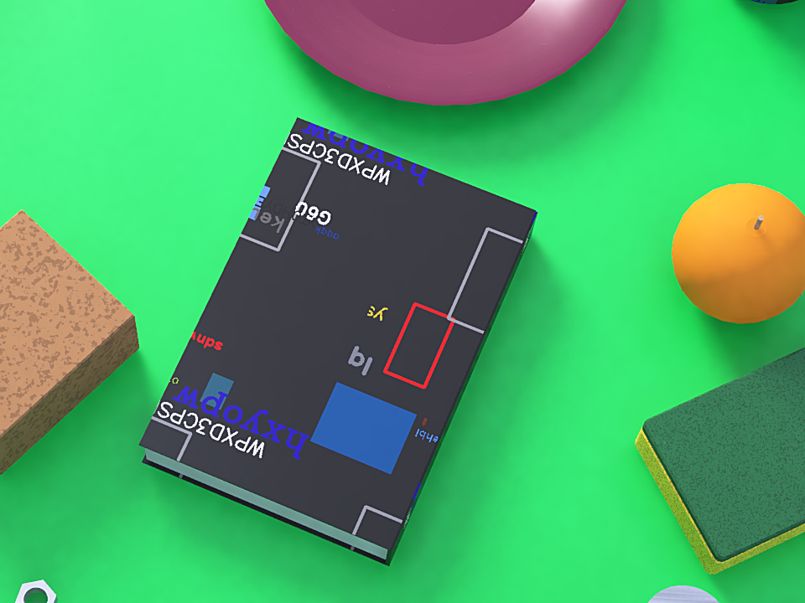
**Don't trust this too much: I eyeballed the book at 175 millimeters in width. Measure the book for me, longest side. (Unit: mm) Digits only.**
179

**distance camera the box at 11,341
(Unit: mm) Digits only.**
980

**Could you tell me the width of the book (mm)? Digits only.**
123

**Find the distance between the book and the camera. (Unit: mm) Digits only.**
998

